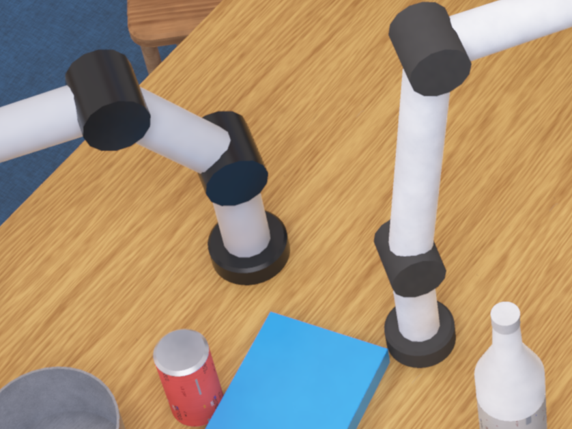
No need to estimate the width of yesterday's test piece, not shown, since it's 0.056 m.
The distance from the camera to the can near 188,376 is 2.1 m.
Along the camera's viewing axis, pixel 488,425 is 2 m out.
